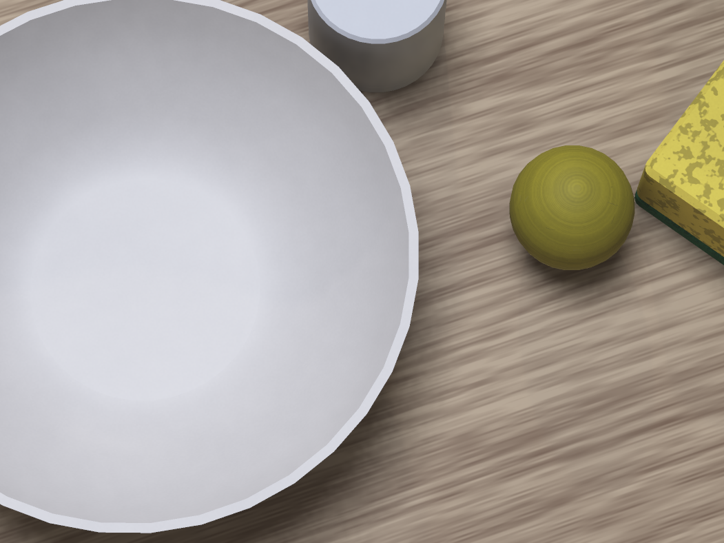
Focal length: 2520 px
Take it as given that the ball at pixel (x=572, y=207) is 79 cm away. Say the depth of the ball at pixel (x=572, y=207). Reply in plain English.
79 cm, going by the figure you gave.
